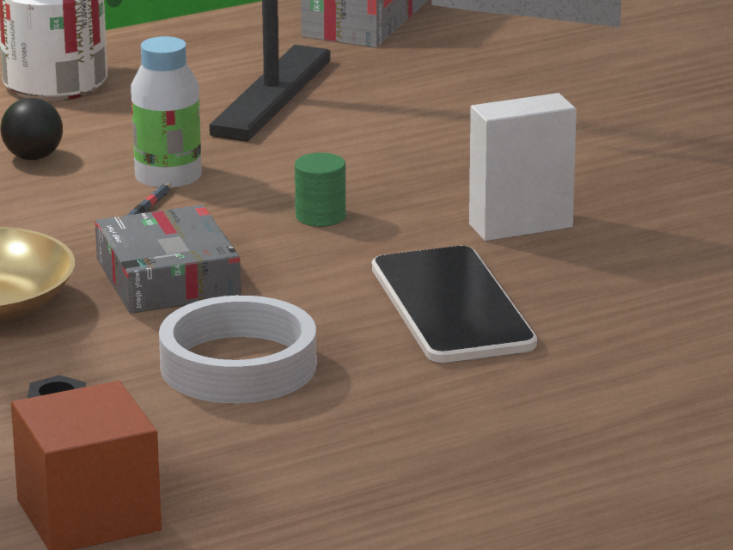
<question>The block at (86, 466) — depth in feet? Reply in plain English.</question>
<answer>The distance between the lens and the block at (86, 466) is 4.9 ft.</answer>
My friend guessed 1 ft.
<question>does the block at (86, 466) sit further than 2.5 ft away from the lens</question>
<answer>yes</answer>
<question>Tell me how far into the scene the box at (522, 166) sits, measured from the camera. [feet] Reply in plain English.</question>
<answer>The box at (522, 166) has a depth from the camera of 6 ft.</answer>
